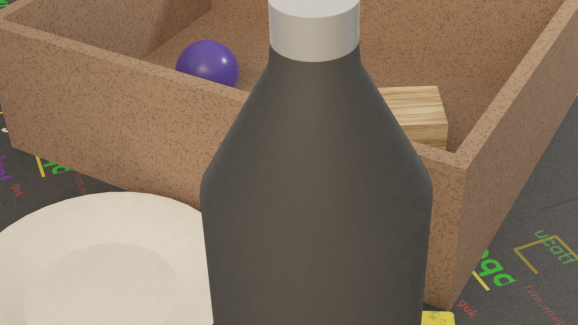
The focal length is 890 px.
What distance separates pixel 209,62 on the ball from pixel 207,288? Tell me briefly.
The direct distance between pixel 209,62 on the ball and pixel 207,288 works out to 23.9cm.
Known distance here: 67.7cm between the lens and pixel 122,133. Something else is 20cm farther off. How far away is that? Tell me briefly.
That comes to 87.7cm.
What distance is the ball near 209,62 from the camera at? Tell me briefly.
Measured from the camera, the ball near 209,62 is 77cm away.
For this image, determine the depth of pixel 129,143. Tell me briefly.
Measured from the camera, pixel 129,143 is 67.9cm away.
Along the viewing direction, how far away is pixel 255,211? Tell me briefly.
The camera sees pixel 255,211 at a depth of 30.6cm.
